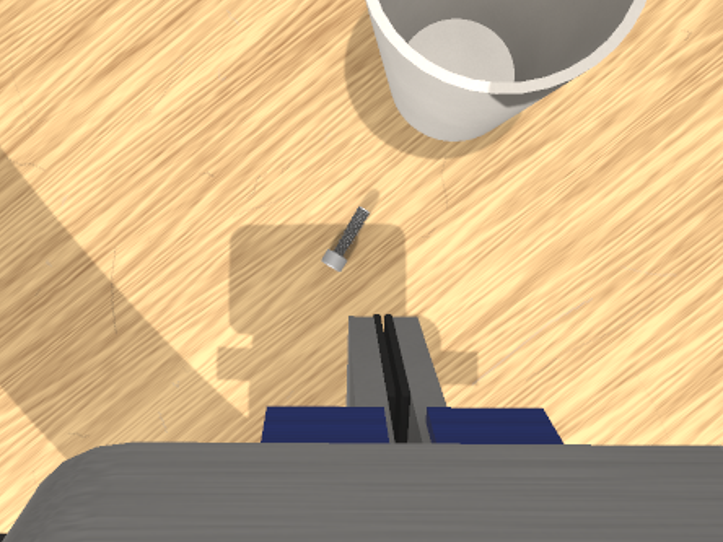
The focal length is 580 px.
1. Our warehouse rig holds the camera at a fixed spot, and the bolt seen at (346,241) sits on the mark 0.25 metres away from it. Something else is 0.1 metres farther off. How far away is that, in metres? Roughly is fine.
That comes to 0.35 metres.
